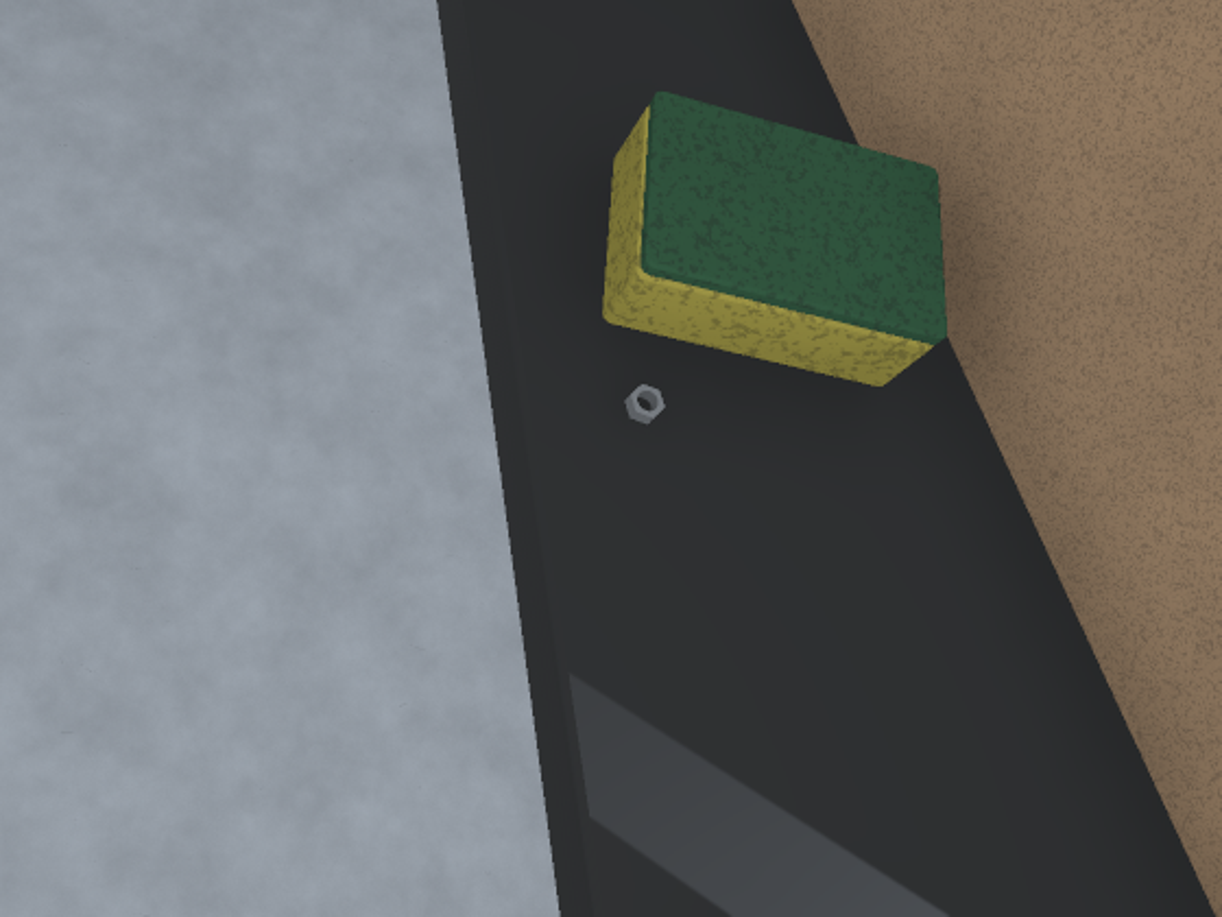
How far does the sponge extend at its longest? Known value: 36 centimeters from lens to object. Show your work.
Distance ≈ 36.0 cm (your figure)
Opposite edges: (611, 201), (944, 280)
Size in the image = √((944 − 611)² + (280 − 201)²) = 342 px
Focal length ≈ 1350 px
Actual size = distance × size in the image ÷ focal length = 36.0 × 342 ÷ 1350 = 9.1 cm
